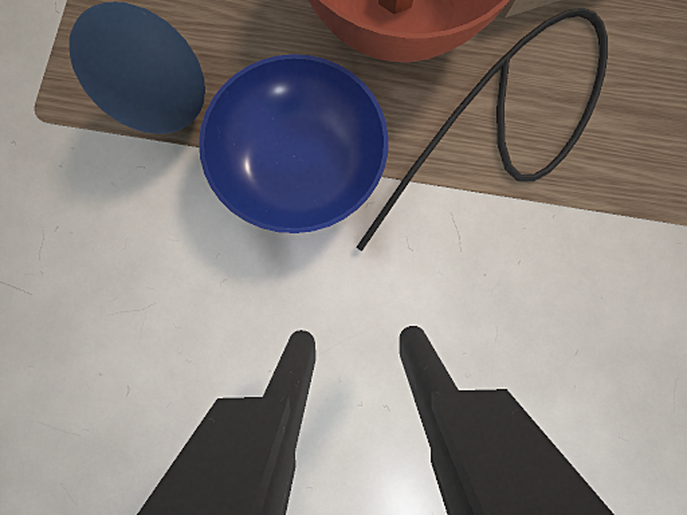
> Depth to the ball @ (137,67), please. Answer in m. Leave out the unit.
0.144
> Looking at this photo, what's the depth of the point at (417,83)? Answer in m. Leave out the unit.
0.209
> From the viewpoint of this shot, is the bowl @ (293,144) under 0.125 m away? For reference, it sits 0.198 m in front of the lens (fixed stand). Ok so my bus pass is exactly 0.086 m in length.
Nope.
